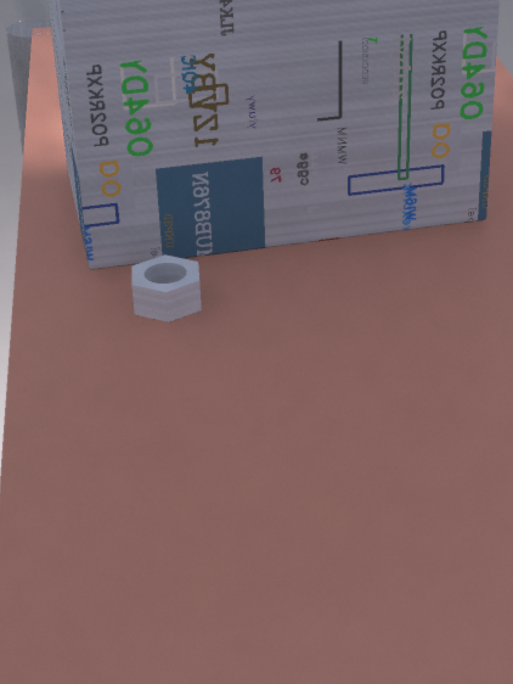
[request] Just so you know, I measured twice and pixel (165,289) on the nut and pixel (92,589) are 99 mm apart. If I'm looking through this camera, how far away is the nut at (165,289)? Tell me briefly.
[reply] Seen from the camera, the nut at (165,289) lies at a depth of 339 mm.
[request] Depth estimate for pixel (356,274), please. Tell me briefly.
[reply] Seen from the camera, pixel (356,274) lies at a depth of 361 mm.
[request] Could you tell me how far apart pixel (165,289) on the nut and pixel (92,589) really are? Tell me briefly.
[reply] Going straight from pixel (165,289) on the nut to pixel (92,589) covers 99 mm.
